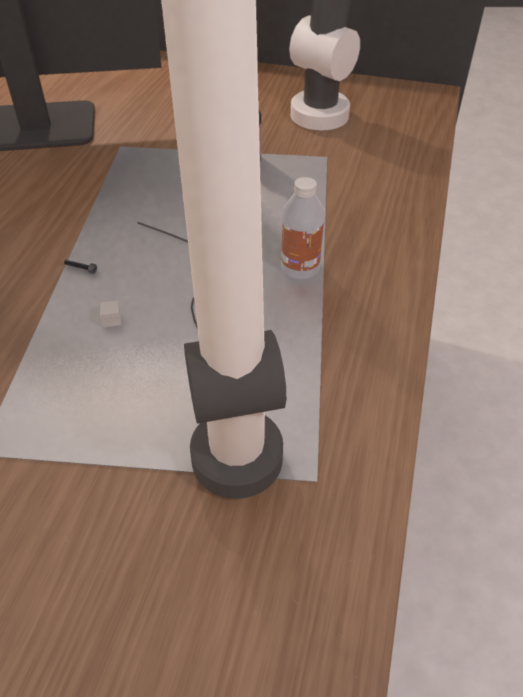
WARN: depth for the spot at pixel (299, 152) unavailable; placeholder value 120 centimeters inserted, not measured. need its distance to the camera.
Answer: About 120.6 centimeters.
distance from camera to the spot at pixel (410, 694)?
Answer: About 128.5 centimeters.
